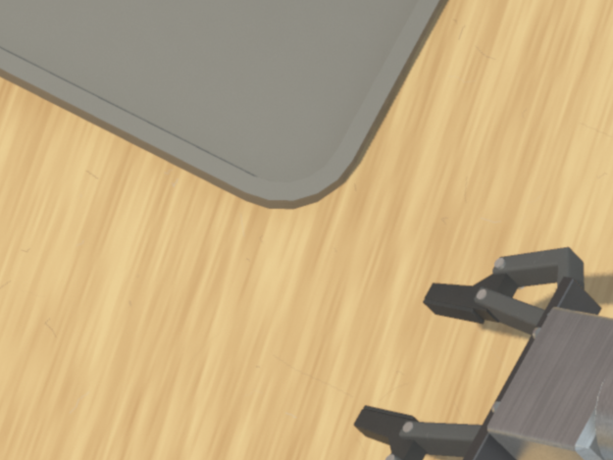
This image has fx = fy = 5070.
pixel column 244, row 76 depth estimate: 212cm.
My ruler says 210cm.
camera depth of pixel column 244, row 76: 210cm.
